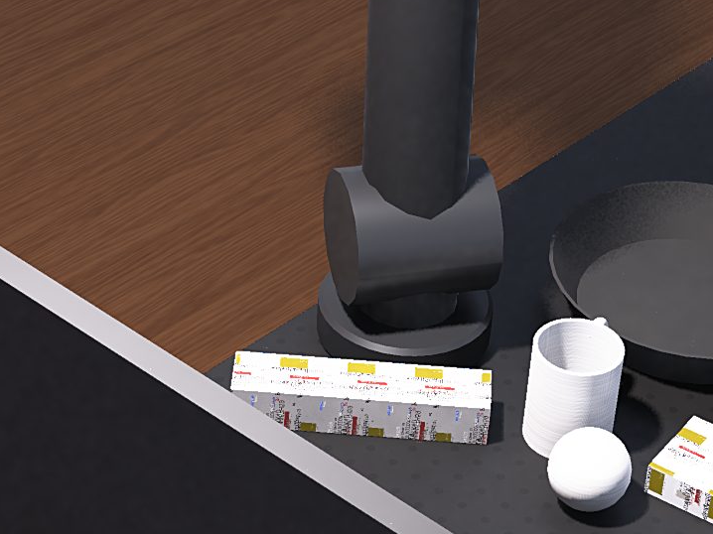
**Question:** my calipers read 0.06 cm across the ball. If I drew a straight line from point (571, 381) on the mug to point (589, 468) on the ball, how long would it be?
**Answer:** 0.07 m

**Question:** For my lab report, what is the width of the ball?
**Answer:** I think there's been a mix-up: it looks like 0.06 m, not 0.06 cm.

